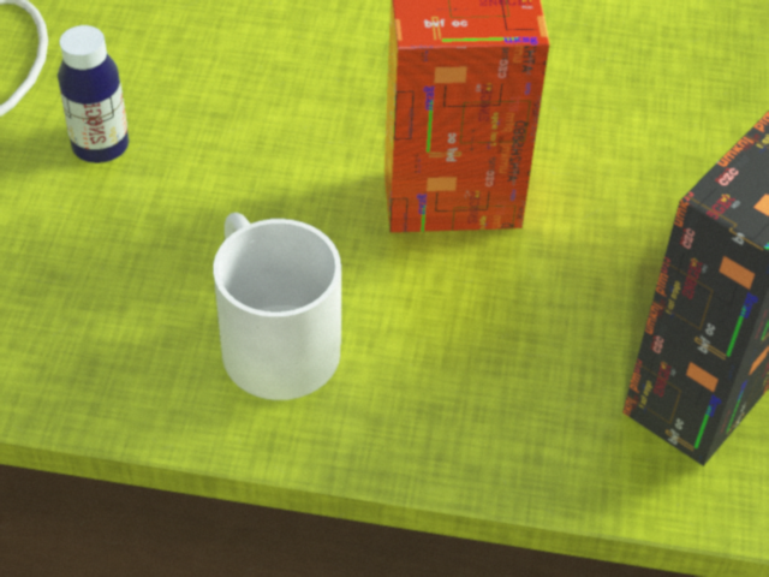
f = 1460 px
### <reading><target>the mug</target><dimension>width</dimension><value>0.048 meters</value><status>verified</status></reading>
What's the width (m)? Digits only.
0.048

